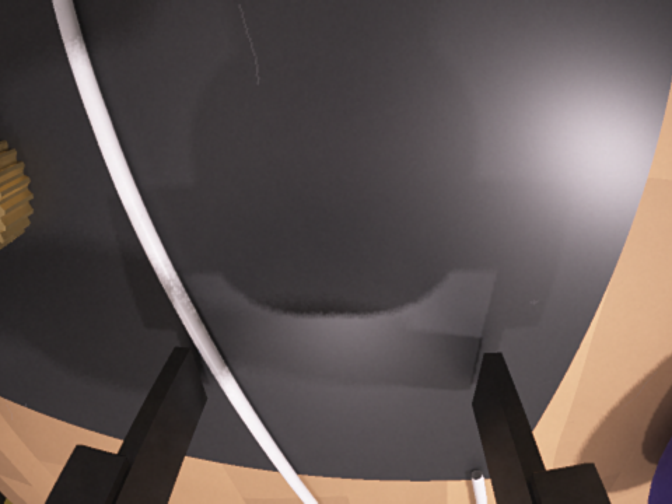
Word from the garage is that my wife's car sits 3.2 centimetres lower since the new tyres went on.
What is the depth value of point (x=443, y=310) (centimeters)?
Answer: 10.9 cm.
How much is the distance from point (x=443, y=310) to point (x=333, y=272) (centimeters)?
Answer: 3.3 cm.
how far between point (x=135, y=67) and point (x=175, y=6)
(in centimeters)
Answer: 1.8 cm.
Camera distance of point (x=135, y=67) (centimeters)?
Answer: 8.3 cm.
